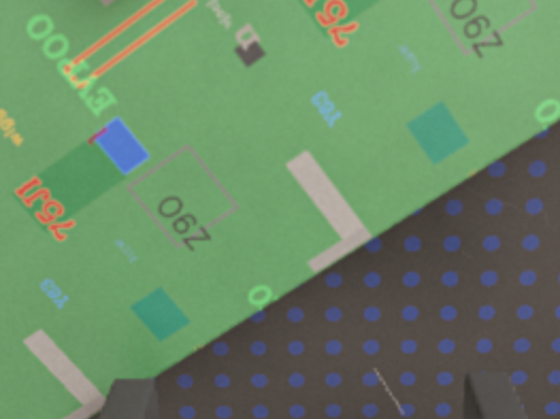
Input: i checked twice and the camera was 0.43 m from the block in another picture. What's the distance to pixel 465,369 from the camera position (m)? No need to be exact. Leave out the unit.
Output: 0.17
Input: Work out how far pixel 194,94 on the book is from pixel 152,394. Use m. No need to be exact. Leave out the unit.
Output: 0.05
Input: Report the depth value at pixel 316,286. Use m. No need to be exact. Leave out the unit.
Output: 0.16
